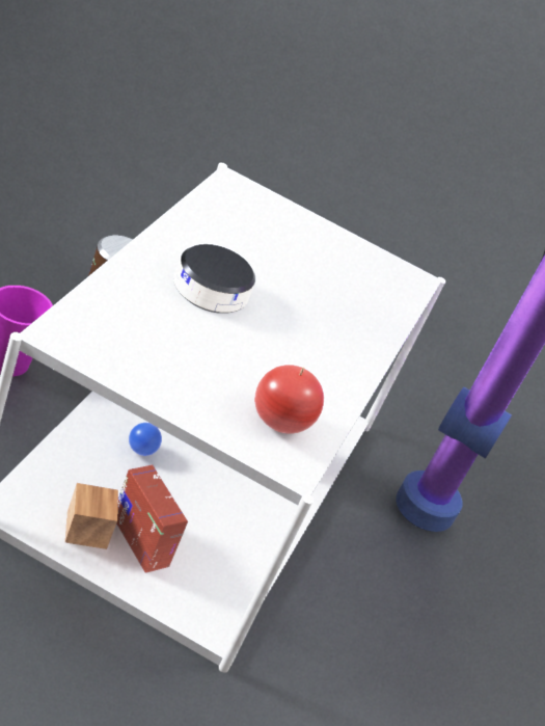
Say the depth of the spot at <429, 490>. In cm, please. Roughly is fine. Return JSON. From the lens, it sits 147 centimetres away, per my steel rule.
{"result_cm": 147}
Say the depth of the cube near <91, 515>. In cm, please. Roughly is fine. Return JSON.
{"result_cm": 124}
